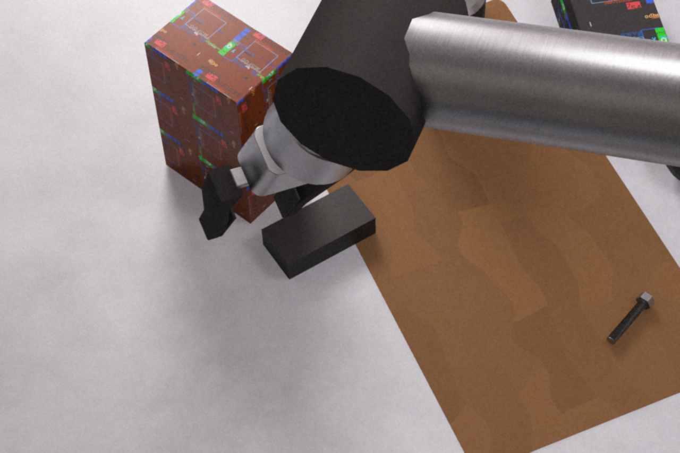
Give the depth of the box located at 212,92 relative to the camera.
1.244 metres
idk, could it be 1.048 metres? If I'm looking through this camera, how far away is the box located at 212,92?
1.244 metres
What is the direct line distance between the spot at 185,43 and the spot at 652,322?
0.439 metres
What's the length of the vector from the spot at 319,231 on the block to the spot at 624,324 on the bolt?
0.261 metres
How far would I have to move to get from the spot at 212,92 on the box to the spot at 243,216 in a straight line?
0.151 metres
